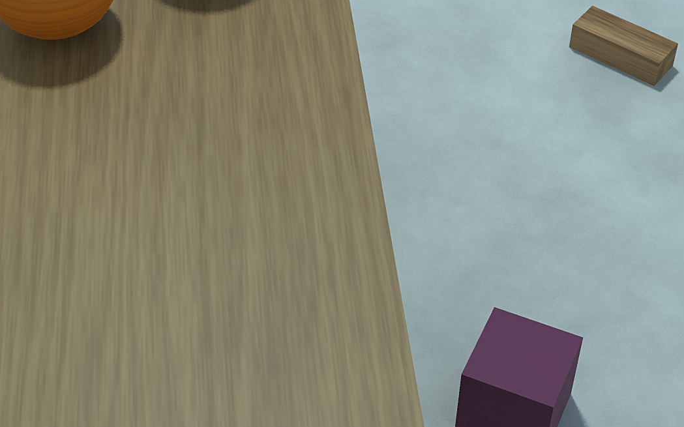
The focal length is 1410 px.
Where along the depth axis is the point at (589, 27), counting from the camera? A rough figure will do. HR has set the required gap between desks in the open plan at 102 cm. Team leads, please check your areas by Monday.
Estimated at 95 cm.
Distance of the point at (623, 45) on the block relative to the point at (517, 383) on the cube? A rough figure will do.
32 cm or so.
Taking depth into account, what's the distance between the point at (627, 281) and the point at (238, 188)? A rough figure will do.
32 cm
